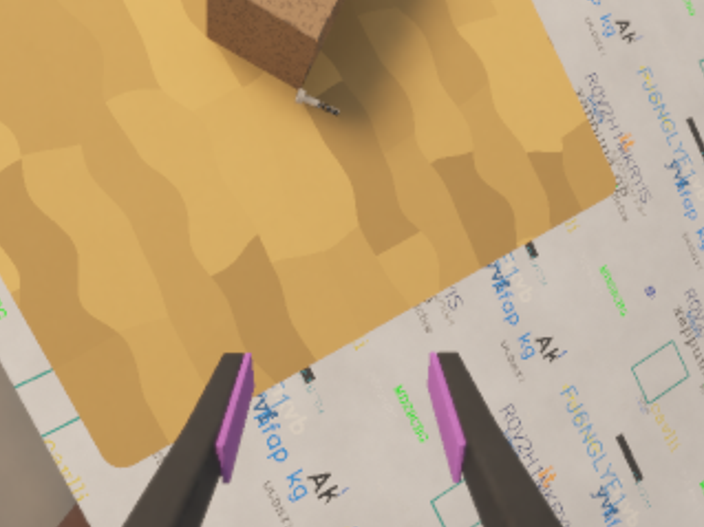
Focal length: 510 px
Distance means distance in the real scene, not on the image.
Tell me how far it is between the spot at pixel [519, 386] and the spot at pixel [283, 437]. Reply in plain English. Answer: Approximately 17.9 centimeters.
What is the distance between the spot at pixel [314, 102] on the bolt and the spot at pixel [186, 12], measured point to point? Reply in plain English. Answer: About 10.1 centimeters.
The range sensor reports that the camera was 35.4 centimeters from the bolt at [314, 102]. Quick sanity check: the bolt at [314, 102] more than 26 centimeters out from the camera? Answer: Yes
